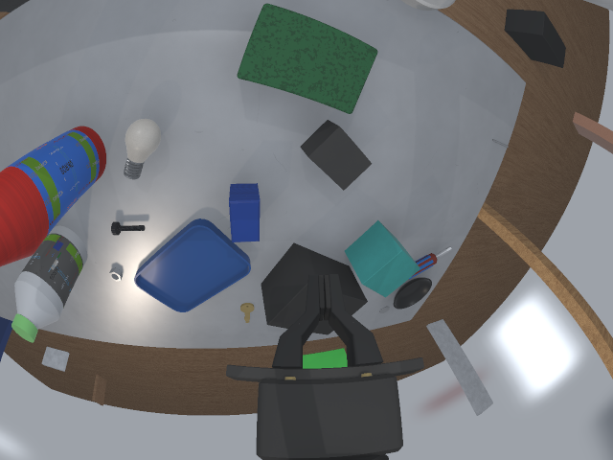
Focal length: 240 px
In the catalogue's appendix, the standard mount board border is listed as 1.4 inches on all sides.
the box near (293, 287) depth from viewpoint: 9.5 inches
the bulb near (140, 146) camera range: 5.7 inches
